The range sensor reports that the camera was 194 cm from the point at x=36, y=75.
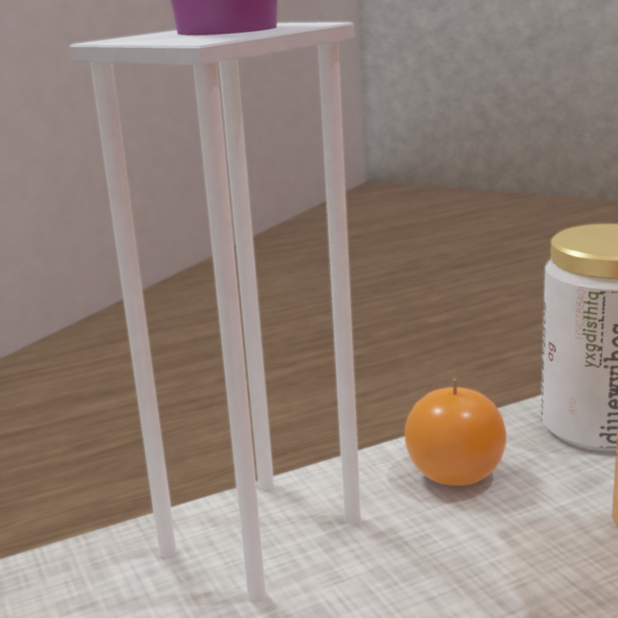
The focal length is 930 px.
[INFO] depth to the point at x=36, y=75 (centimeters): 194
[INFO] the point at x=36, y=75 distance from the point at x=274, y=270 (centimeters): 76.7
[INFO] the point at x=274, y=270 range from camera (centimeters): 239.5
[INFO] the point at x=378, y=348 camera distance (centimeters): 188.5
